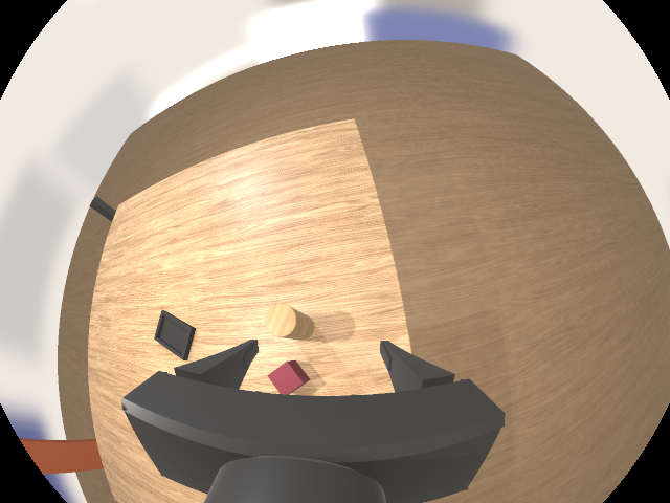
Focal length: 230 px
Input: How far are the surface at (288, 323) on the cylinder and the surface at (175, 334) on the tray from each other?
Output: A string stretched from the surface at (288, 323) on the cylinder to the surface at (175, 334) on the tray would measure 298 mm.
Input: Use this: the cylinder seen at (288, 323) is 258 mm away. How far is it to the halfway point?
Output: It works out to 129 mm.
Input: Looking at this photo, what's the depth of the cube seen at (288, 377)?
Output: The distance between the lens and the cube seen at (288, 377) is 275 mm.
